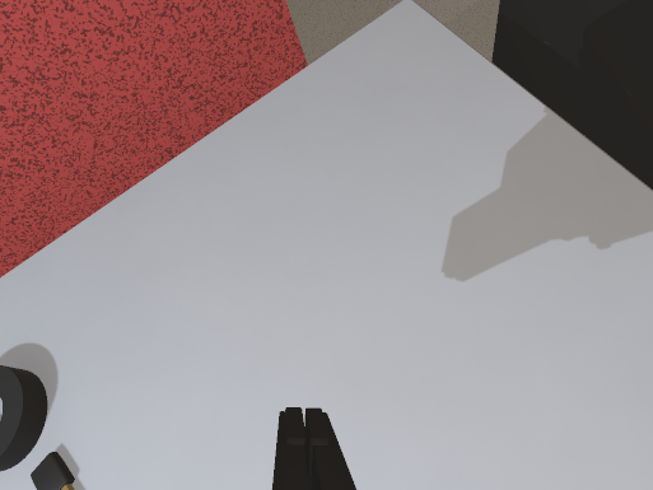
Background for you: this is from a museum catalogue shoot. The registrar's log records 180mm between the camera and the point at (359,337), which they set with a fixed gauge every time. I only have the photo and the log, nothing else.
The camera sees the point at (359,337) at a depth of 180mm.
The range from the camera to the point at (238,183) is 223mm.
